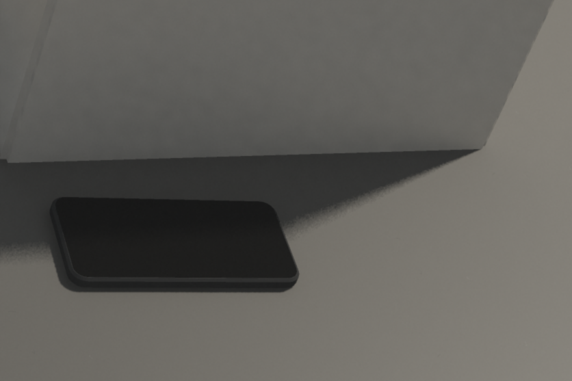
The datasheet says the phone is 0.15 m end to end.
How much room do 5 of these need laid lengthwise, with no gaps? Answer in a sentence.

It works out to 0.75 m.

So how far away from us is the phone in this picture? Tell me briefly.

1.35 m.

